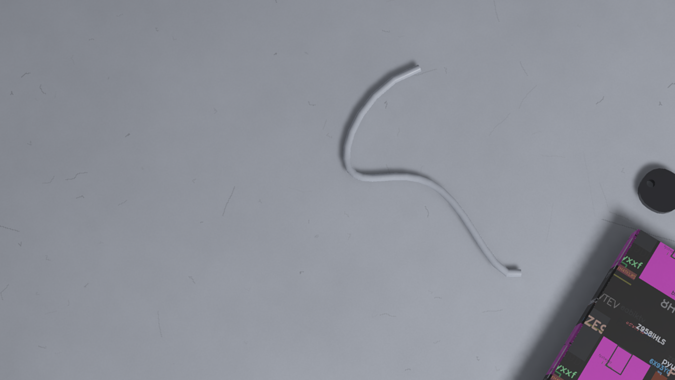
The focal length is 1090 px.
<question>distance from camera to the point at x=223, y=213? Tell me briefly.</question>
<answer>The distance between the lens and the point at x=223, y=213 is 52.8cm.</answer>
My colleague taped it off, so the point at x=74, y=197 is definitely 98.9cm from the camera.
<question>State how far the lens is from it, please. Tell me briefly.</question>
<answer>The camera is separated from the point at x=74, y=197 by 98.9cm.</answer>
